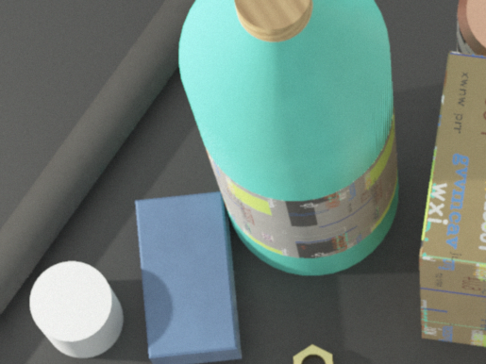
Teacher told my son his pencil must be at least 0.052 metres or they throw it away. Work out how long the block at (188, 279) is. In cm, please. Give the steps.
Depth ≈ 122.2 cm
Opposite edges: (180, 196), (196, 363)
Size in pixels = sqrt((196 - 180)^2 + (363 - 196)^2) = 168 px
Focal length ≈ 2460 px
True size = depth * size in pixels / focal length = 122.2 * 168 / 2460 = 8.3 cm
